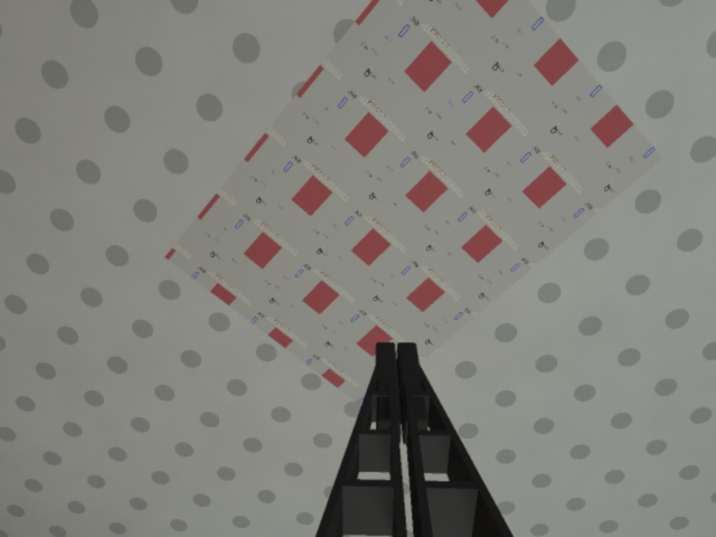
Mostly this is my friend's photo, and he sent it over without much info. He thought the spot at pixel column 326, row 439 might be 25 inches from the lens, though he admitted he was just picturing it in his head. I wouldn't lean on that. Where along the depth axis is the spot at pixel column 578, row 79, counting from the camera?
Maybe 12.2 inches.

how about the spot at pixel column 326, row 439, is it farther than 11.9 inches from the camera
Yes

